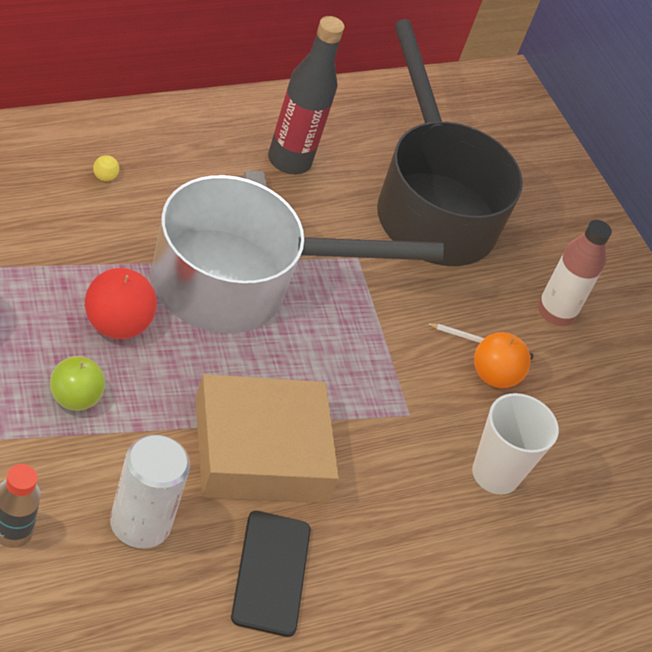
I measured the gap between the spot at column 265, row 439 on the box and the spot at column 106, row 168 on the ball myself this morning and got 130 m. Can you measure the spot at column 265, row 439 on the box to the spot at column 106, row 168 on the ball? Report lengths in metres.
That 130 m doesn't fit this picture. I'd estimate 0.45 m.

